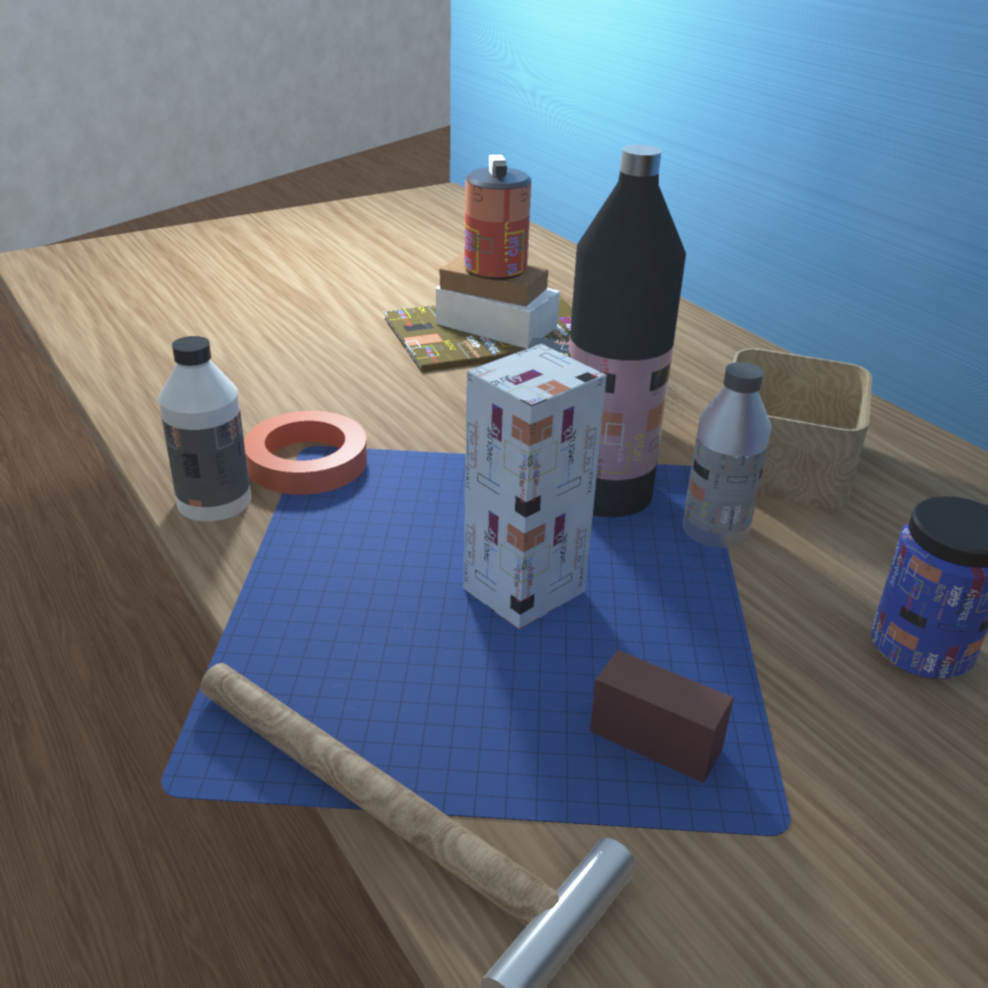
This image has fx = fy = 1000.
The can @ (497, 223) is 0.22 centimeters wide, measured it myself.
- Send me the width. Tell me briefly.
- About 7.1 centimeters, going by the photo. Is 0.22 centimeters a typo?
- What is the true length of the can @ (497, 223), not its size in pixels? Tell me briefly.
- It's about 11.2 centimeters long.
